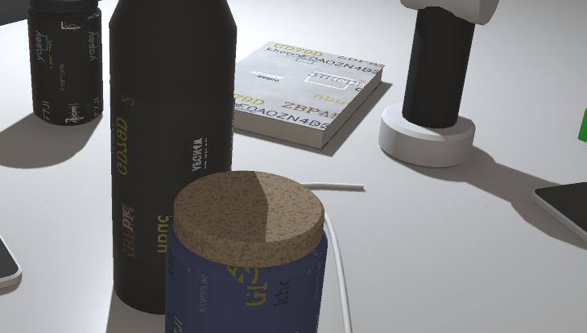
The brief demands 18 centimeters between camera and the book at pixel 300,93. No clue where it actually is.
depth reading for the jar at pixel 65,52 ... 73.6 centimeters
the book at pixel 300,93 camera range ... 84.5 centimeters
